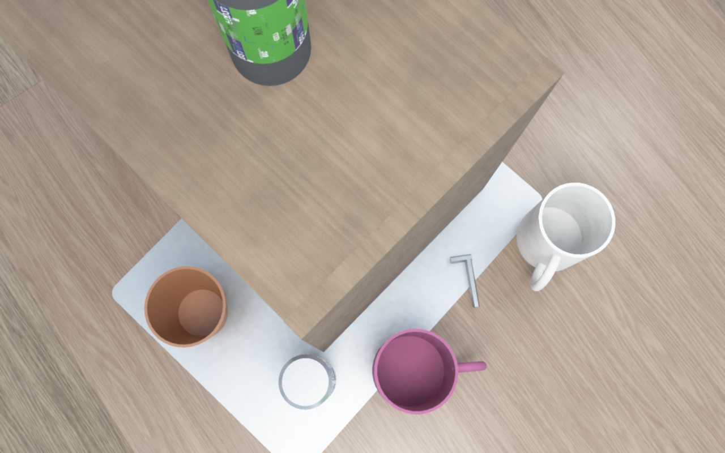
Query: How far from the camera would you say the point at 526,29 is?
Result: 92.8 cm
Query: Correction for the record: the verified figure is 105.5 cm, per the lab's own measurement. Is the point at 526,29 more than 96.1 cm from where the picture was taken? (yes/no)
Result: yes
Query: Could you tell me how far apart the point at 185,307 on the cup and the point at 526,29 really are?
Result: 61.7 cm
